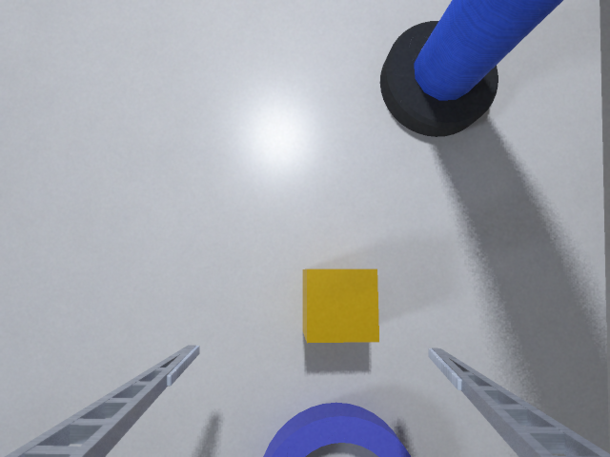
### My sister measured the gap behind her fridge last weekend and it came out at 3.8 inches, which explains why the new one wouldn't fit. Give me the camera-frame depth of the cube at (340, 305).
The distance from the camera to the cube at (340, 305) is 8.4 inches.

